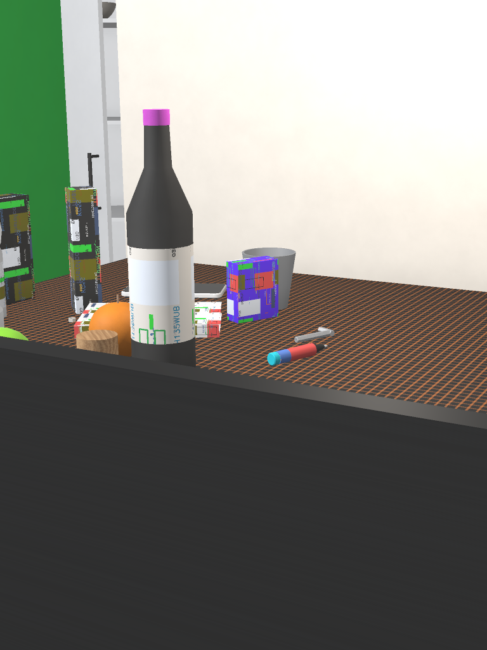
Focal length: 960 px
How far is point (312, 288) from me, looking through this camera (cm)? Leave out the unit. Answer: 156.6
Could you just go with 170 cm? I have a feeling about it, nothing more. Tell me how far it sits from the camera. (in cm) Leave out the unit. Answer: 156.6
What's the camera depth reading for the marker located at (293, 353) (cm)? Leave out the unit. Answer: 115.7
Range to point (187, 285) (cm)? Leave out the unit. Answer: 109.5
